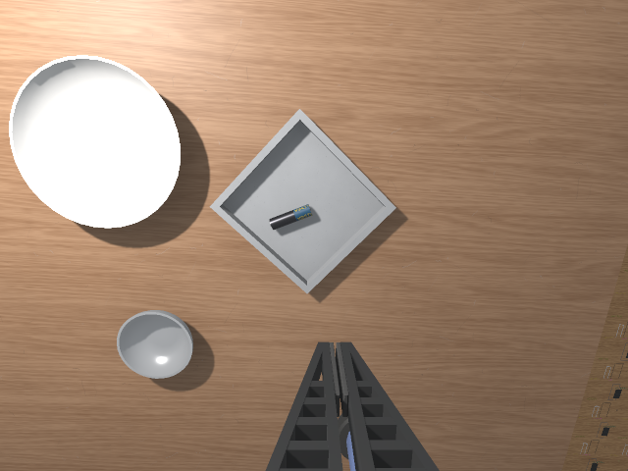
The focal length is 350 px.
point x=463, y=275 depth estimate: 446 mm
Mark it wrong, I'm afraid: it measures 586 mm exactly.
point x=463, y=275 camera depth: 586 mm
